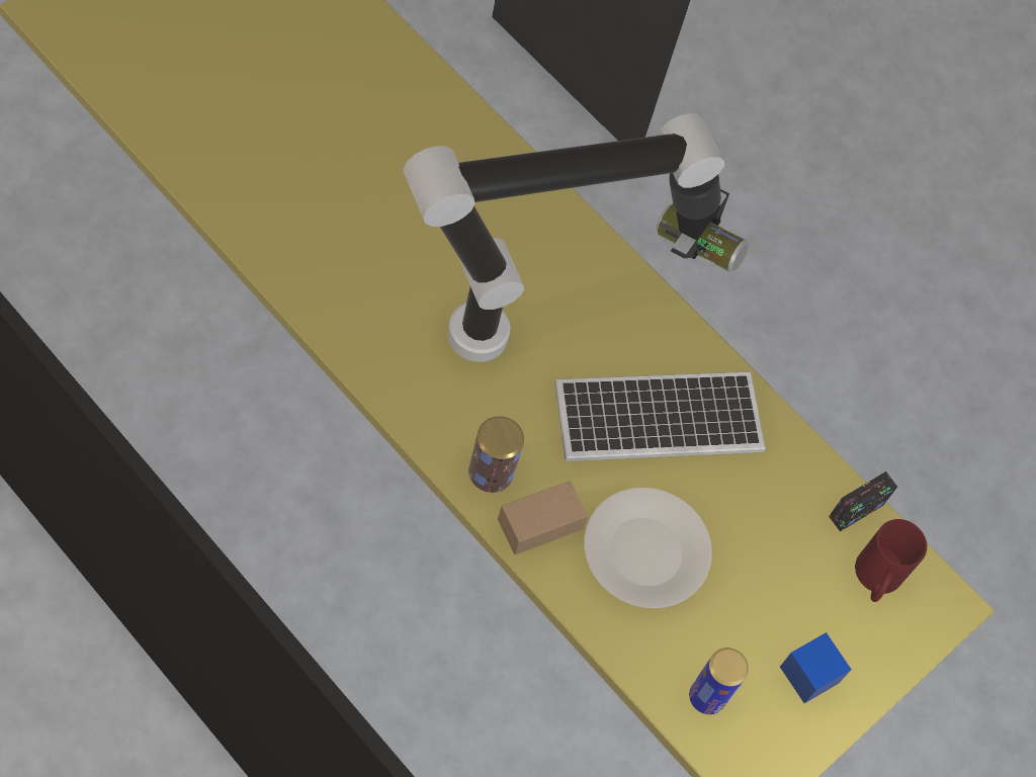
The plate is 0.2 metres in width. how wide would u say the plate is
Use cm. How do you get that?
Physical size = 20.0 cm (your figure)
No estimate is needed, so the answer is 20.0 cm.
